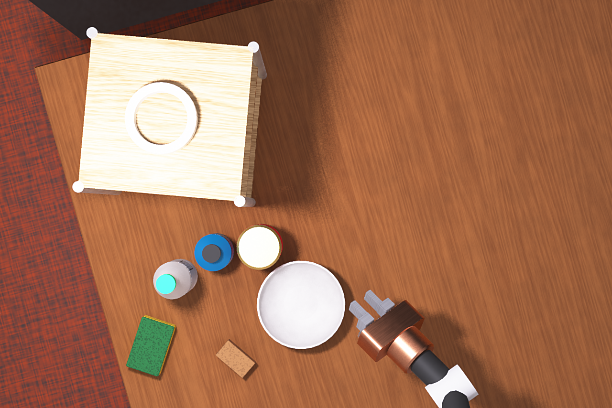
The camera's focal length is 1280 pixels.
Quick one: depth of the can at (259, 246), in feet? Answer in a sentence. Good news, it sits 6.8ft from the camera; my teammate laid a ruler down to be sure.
The distance from the camera to the can at (259, 246) is 6.8ft.
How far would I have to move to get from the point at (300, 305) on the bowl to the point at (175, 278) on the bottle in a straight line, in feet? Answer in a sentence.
Taking depth into account, the point at (300, 305) on the bowl and the point at (175, 278) on the bottle are 0.9ft apart.
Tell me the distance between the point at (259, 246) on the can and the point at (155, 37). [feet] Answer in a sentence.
A string stretched from the point at (259, 246) on the can to the point at (155, 37) would measure 1.4ft.
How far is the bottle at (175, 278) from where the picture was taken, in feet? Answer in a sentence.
The range from the camera to the bottle at (175, 278) is 6.5ft.
